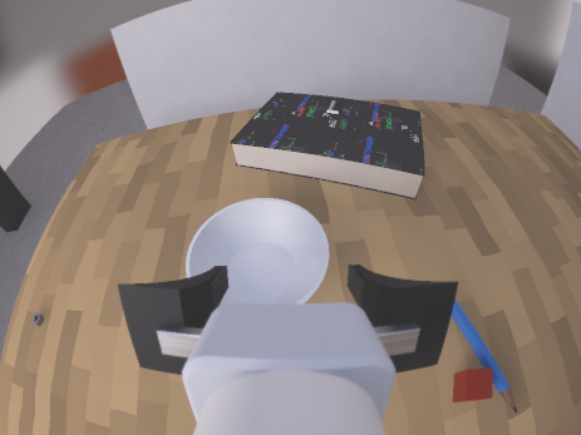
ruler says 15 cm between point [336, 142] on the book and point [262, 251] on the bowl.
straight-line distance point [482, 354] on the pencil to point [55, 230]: 54.2 cm
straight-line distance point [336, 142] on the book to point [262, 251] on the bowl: 15 cm
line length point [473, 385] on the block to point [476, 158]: 31.6 cm
